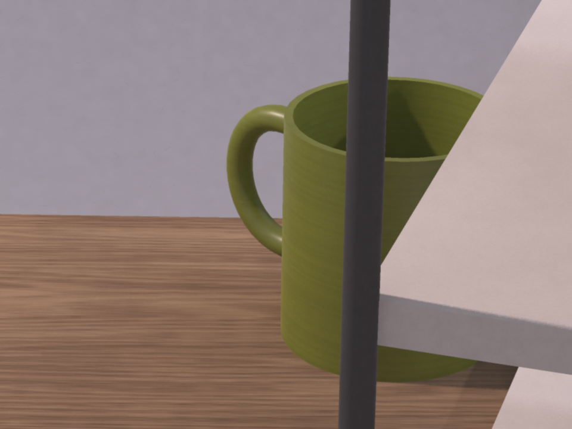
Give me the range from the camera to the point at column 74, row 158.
About 3.307 m.
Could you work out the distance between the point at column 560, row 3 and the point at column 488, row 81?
About 2.918 m.
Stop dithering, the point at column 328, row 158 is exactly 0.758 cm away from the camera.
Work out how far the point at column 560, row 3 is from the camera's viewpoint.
About 0.711 m.
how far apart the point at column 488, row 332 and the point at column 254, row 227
About 0.331 m.
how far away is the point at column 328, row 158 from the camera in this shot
That 0.758 cm doesn't fit this picture. I'd estimate 0.758 m.
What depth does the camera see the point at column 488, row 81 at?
About 3.615 m.
